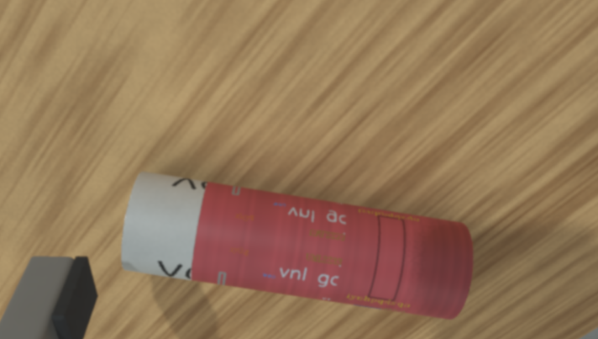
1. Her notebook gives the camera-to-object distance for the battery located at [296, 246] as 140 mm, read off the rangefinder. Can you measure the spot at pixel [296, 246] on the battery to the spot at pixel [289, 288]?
Measured point to point, the spot at pixel [296, 246] on the battery and the spot at pixel [289, 288] are 11 mm apart.
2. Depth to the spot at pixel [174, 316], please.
Measured from the camera, the spot at pixel [174, 316] is 185 mm away.
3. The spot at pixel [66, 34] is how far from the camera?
Along the camera's viewing axis, the spot at pixel [66, 34] is 135 mm out.
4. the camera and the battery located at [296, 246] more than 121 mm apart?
yes
